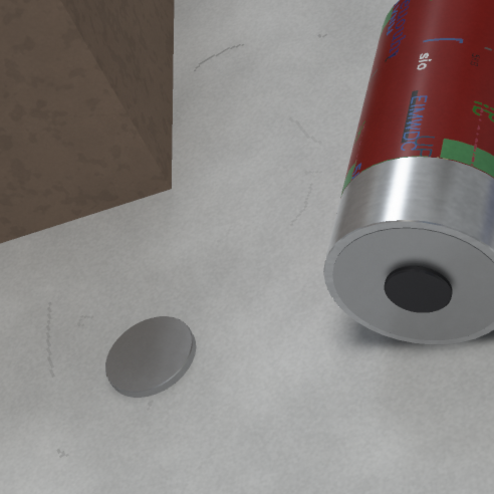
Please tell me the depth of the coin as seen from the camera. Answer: 0.296 m
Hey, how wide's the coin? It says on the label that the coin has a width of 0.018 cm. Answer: It looks closer to 0.018 m, so I'd double-check that 0.018 cm.
